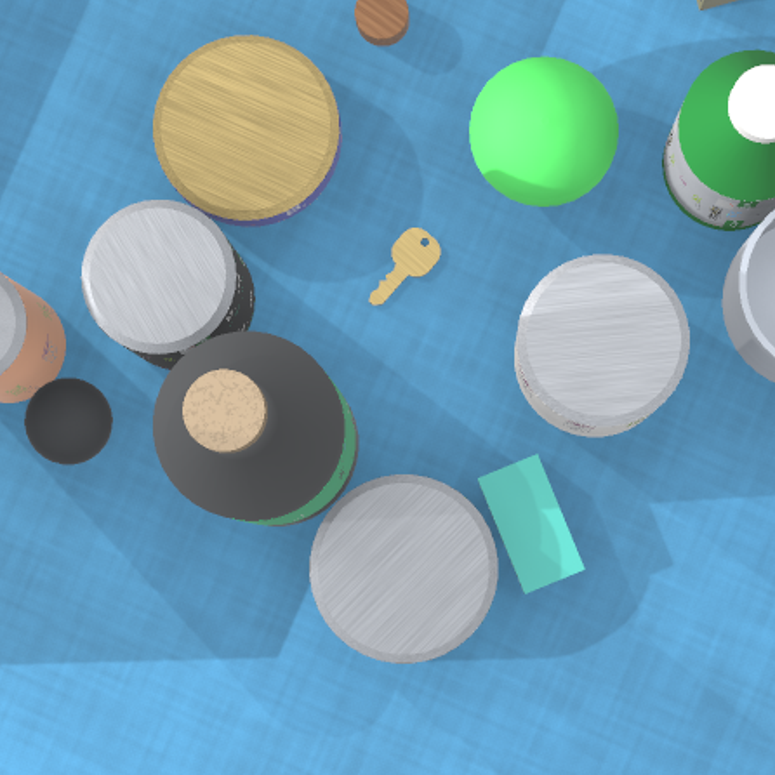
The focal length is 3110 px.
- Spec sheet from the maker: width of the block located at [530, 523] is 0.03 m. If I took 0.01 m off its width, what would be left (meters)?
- 0.02 m
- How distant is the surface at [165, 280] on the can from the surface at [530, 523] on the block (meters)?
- 0.22 m
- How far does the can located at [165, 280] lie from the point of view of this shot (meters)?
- 1.36 m
